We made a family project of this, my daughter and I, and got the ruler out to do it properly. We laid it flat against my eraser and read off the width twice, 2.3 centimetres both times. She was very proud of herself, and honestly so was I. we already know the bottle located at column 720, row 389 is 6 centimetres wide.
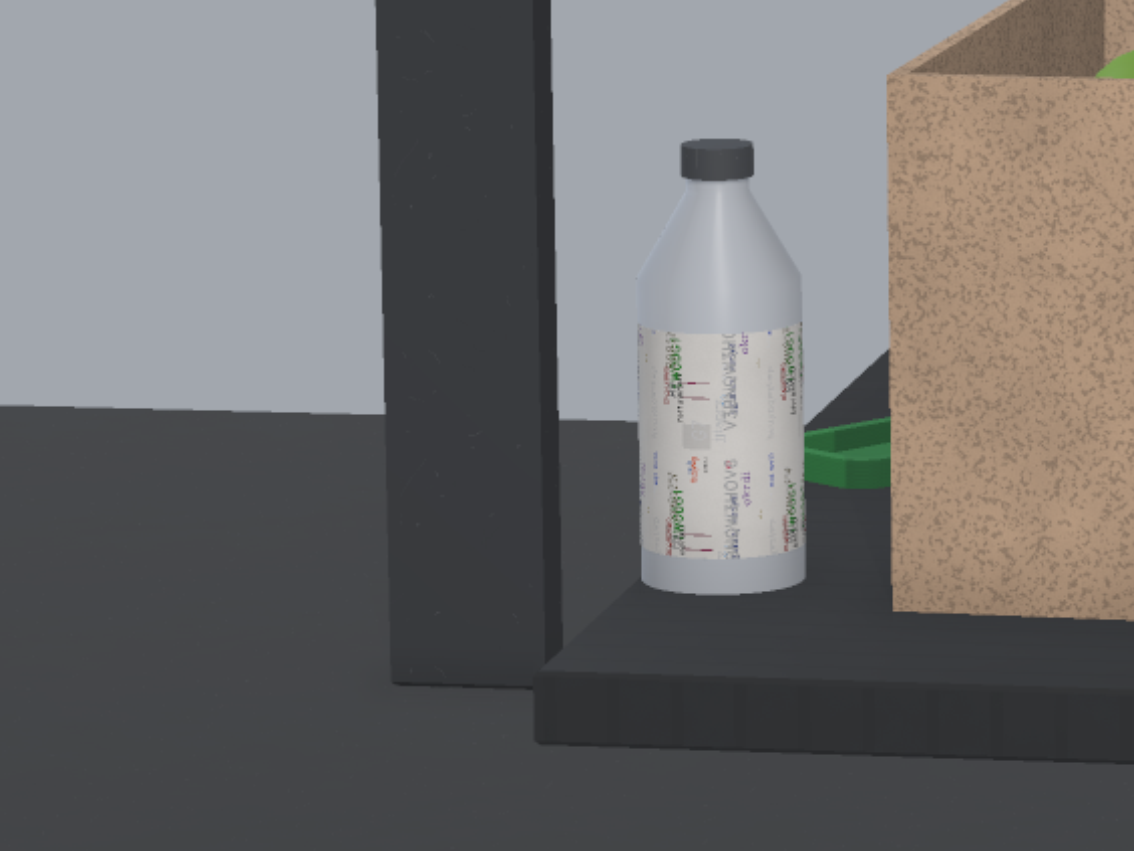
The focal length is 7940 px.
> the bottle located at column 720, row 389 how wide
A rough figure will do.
6 centimetres
